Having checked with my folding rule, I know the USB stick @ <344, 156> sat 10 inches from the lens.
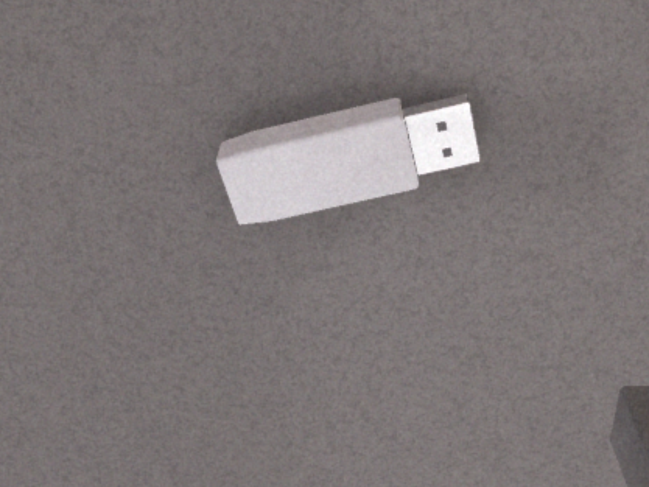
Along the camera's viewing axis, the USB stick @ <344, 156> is 10 inches out.
